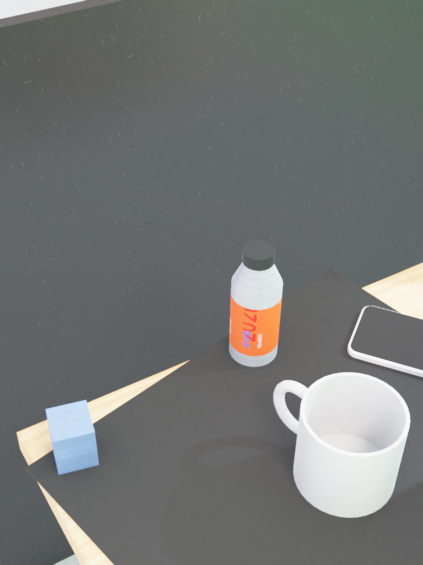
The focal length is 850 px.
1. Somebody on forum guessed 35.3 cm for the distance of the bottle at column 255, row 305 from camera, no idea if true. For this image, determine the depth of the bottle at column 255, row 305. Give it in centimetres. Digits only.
79.6
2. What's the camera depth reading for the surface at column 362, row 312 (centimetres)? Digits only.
90
